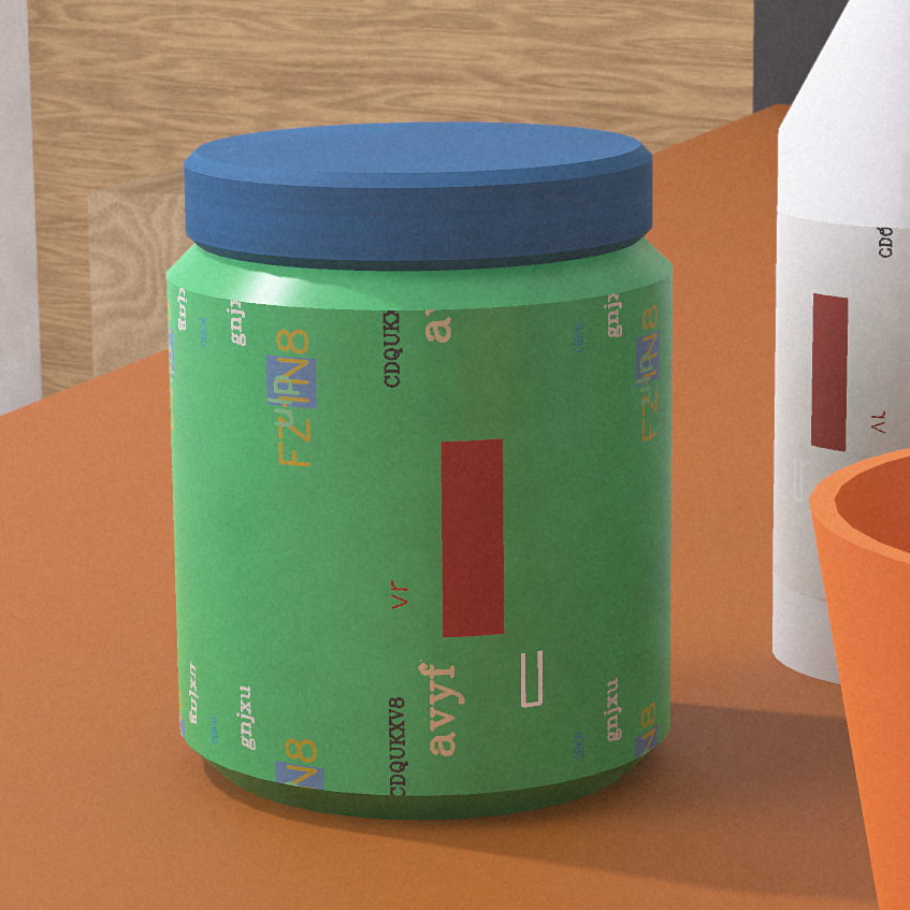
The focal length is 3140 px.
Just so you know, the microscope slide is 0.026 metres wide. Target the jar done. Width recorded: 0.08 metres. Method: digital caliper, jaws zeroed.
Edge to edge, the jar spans 0.08 metres.
